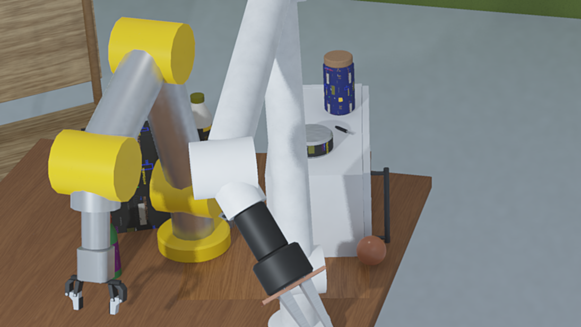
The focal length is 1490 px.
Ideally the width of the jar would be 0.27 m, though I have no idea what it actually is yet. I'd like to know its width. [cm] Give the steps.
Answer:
Distance from the camera ≈ 295.0 cm
Opposite edges: (323, 83), (354, 82)
Apparent size = sqrt((354 - 323)^2 + (83 - 82)^2) = 31 px
Physical size = distance from the camera * apparent size / focal length = 295.0 * 31 / 1490 = 6.1 cm
